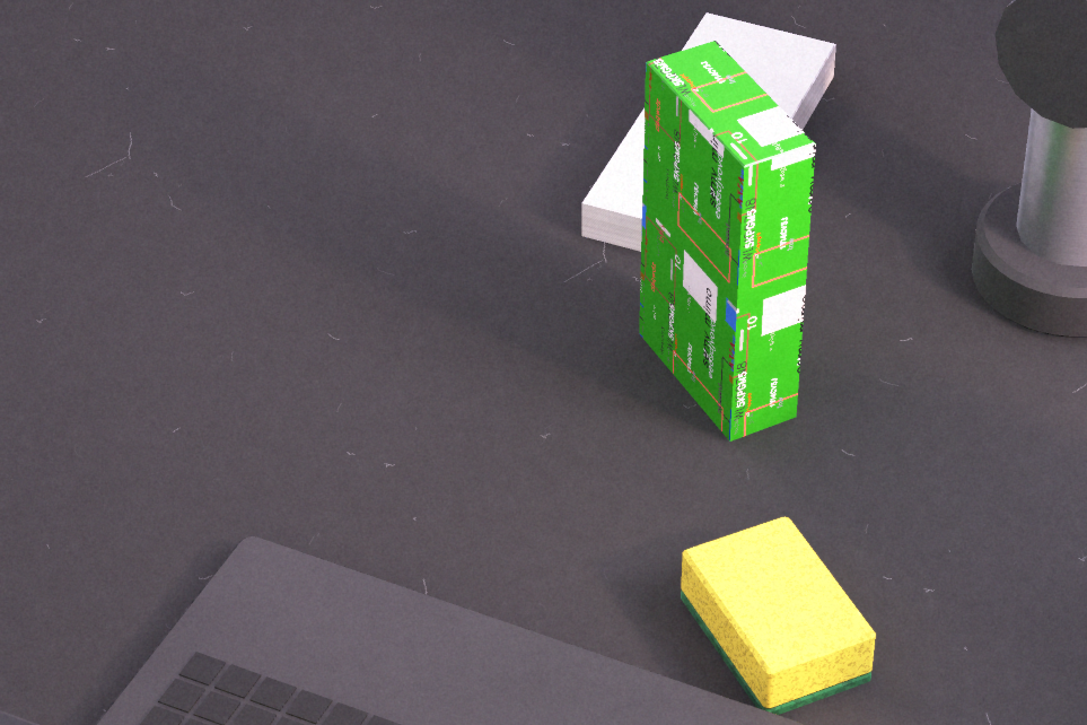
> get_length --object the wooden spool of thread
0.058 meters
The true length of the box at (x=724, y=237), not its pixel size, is 0.2 meters.
